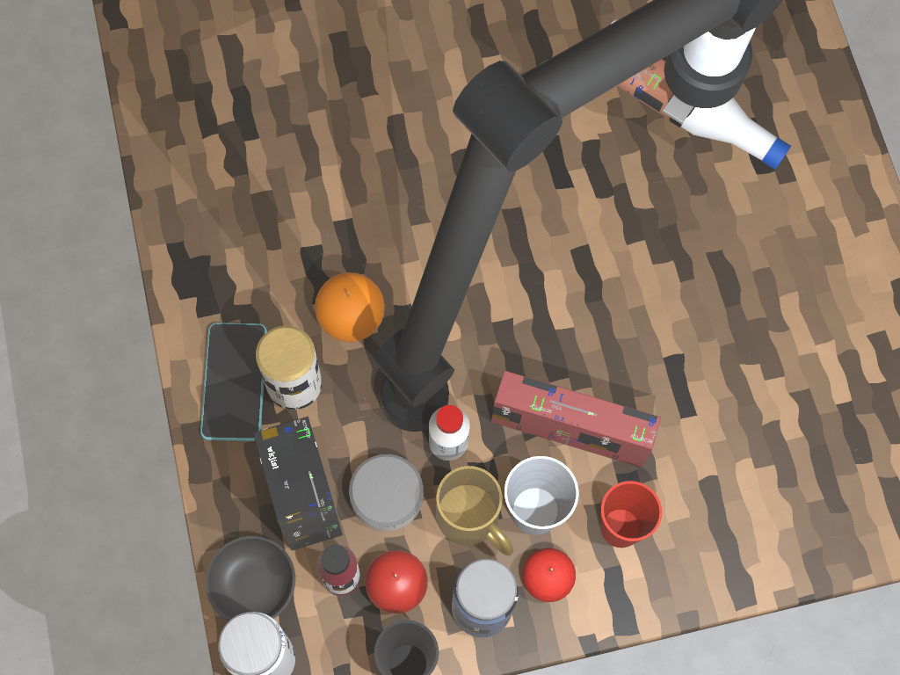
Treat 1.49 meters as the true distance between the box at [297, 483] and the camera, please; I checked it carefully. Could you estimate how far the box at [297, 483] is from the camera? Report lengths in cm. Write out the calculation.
Distance from the camera ≈ 149.0 cm (from the question)
No estimate is needed, so the answer is 149.0 cm.
